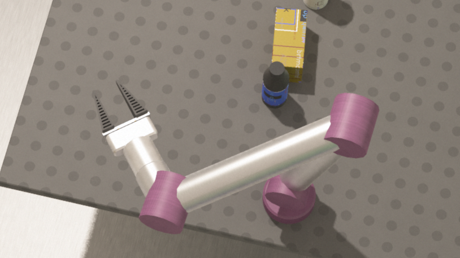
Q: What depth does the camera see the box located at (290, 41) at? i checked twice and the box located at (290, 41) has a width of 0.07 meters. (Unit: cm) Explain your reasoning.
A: Physical span = 7.0 cm (from the question)
Edge pixels: (273, 44), (304, 46)
Apparent span = sqrt((304 - 273)^2 + (46 - 44)^2) = 31 px
Focal length ≈ 1670 px
Distance = focal length * physical span / apparent span = 1670 * 7.0 / 31 = 377.1 cm
